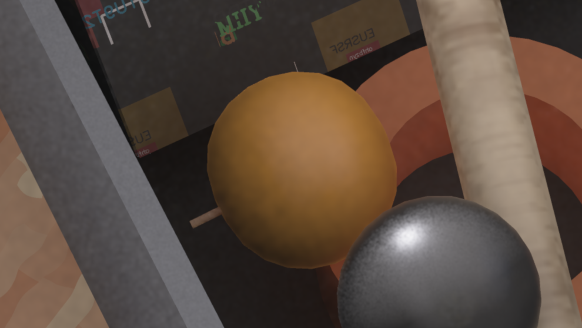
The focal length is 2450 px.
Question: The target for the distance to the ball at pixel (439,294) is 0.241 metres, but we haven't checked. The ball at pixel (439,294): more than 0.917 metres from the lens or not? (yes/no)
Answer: No.

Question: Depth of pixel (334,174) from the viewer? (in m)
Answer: Roughly 0.73 metres.

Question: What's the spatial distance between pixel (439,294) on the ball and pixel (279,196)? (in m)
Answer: Roughly 0.092 metres in a straight line.

